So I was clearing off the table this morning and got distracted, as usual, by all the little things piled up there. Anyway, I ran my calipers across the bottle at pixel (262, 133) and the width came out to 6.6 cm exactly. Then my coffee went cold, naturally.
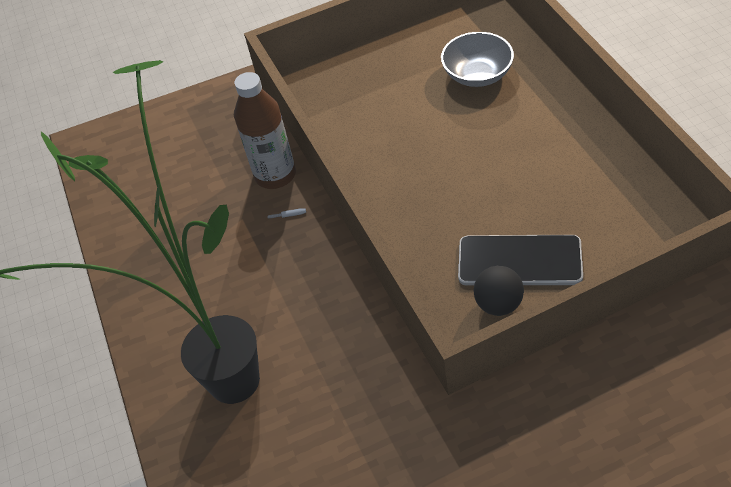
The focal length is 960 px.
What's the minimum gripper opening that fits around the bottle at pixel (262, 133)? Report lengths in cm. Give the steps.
Actual size ≈ 6.6 cm (as stated)
No estimate is needed, so the answer is 6.6 cm.
